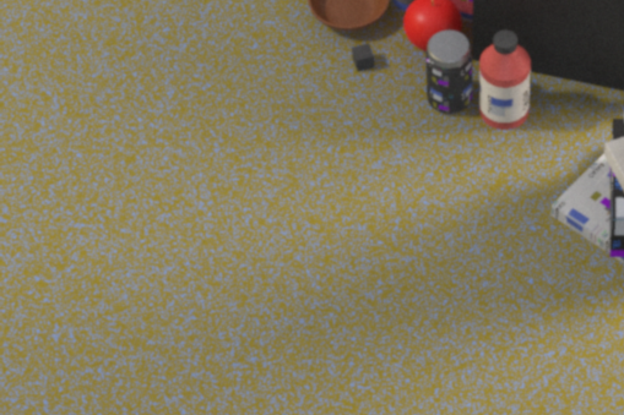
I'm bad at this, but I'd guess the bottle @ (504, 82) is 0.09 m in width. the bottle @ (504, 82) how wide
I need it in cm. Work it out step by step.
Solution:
Depth: about 283.3 cm
Opposite edges: (481, 80), (528, 80)
Size in pixels = 528 - 481 = 47 px
Focal length: about 2220 px
Actual size = depth * size in pixels / focal length = 283.3 * 47 / 2220 = 6.0 cm
